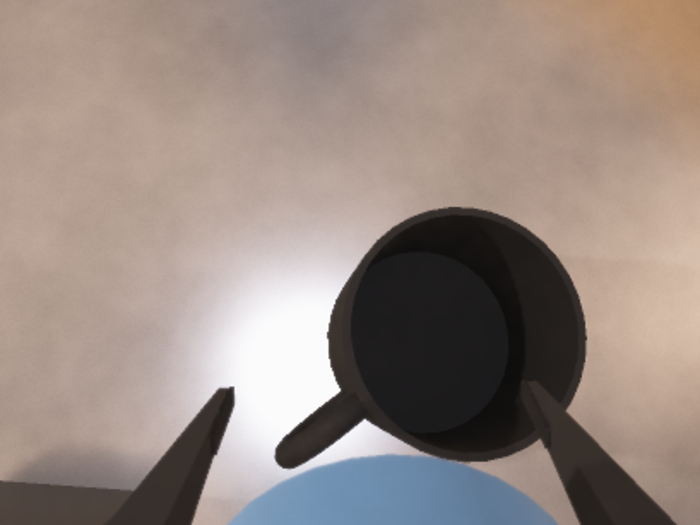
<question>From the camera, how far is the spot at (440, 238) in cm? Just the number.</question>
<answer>26.8</answer>
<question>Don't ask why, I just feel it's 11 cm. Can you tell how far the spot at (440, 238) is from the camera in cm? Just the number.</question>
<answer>26.8</answer>
